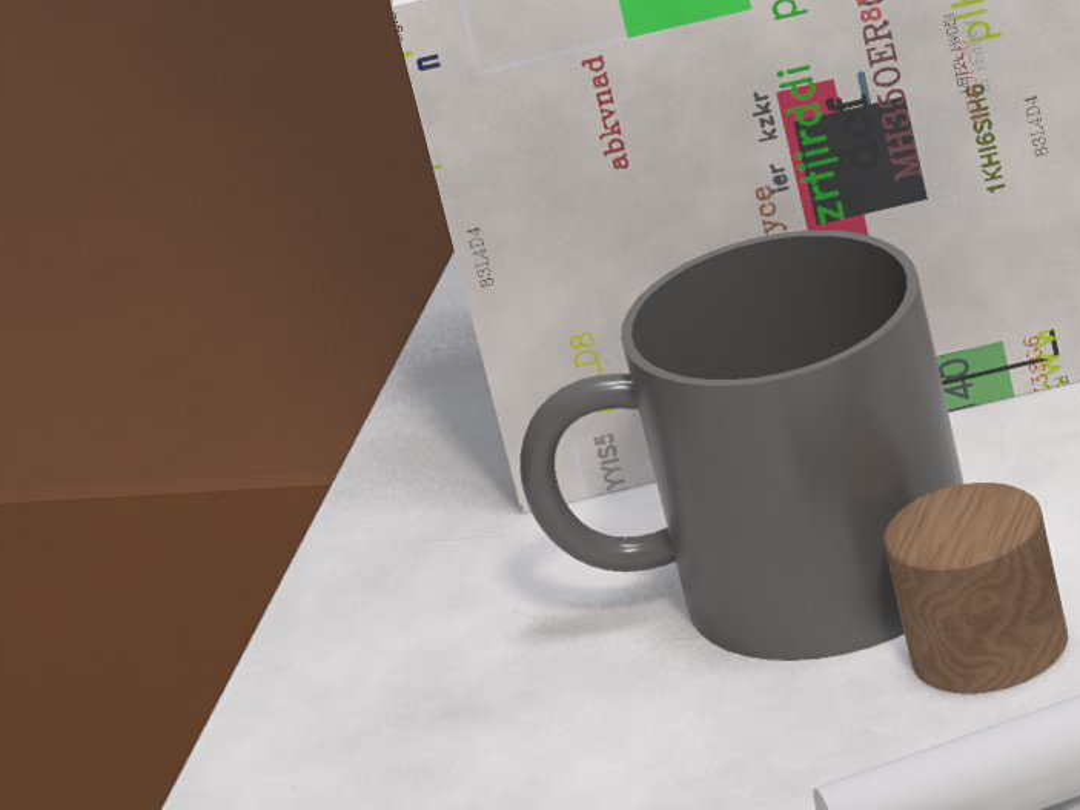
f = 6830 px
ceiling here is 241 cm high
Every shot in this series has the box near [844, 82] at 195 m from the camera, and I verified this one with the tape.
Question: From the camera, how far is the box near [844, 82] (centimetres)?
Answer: That 195 m doesn't fit this picture. I'd estimate 195 cm.

